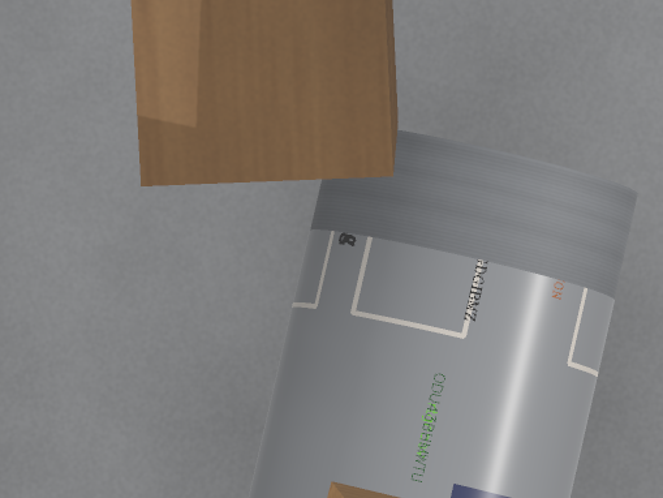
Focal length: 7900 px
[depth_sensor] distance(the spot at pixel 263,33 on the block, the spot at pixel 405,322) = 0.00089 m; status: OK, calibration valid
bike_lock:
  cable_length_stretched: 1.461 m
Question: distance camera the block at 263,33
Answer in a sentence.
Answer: It's 1.043 m away.

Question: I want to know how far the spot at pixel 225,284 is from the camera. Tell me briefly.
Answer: Depth: 1.111 m.

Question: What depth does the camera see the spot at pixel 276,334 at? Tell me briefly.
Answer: Roughly 1.111 m.

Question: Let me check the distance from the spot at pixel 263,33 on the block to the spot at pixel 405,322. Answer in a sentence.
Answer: I think there's been a mix-up: it looks like 0.051 m, not 0.00089 m.

